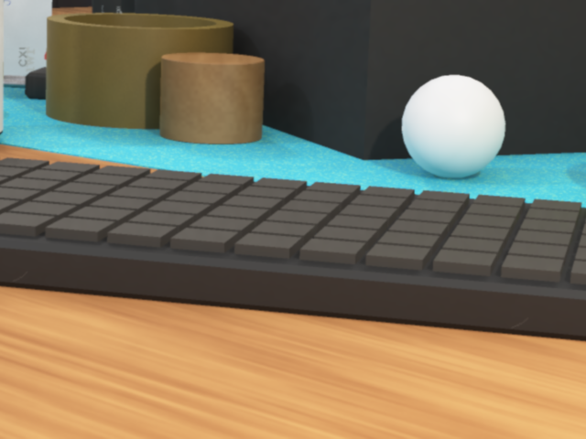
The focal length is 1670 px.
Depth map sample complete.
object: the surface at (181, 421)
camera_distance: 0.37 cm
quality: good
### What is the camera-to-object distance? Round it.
That 0.37 cm doesn't fit this picture. I'd estimate 0.37 m.

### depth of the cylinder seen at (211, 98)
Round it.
About 0.76 m

